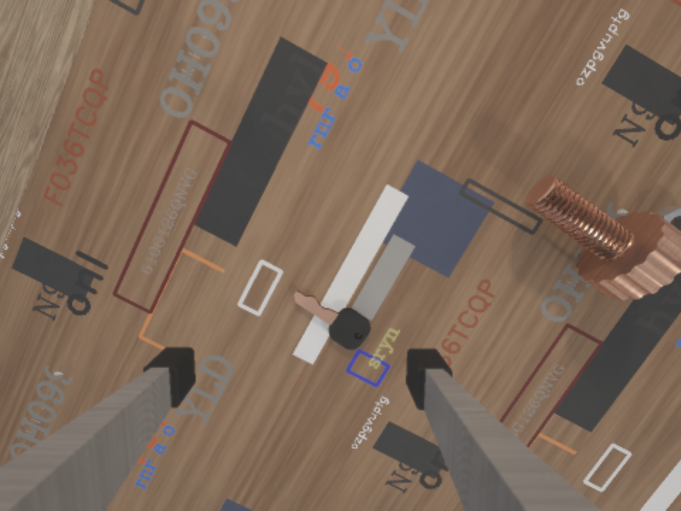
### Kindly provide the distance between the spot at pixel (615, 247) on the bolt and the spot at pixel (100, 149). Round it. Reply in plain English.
Straight-line distance, the spot at pixel (615, 247) on the bolt to the spot at pixel (100, 149): 0.24 m.

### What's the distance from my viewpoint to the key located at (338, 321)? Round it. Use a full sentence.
The z-distance from the camera to the key located at (338, 321) is 0.19 m.

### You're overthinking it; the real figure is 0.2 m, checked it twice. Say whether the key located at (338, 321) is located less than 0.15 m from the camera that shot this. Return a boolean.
false

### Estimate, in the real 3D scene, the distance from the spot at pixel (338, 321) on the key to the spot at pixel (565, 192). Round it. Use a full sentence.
The vector from the spot at pixel (338, 321) on the key to the spot at pixel (565, 192) has a length of 0.12 m.

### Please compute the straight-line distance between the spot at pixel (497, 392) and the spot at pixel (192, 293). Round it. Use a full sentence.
The direct distance between the spot at pixel (497, 392) and the spot at pixel (192, 293) works out to 0.18 m.

